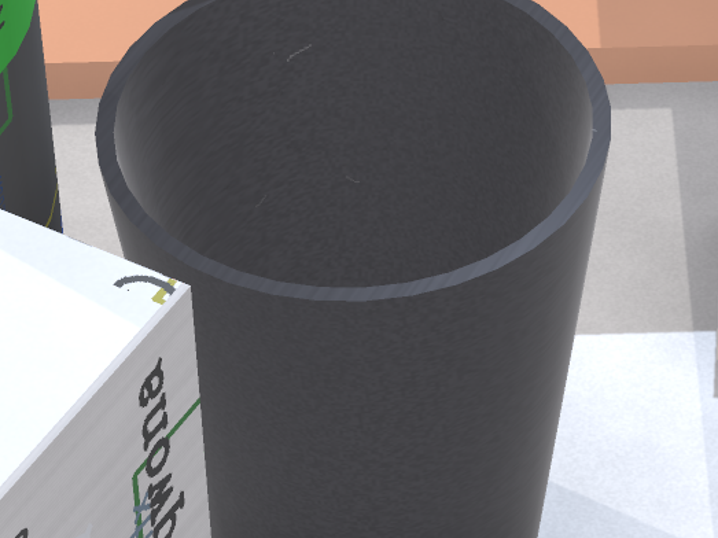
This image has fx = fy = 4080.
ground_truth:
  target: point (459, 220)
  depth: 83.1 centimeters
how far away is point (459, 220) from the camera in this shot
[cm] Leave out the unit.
83.1
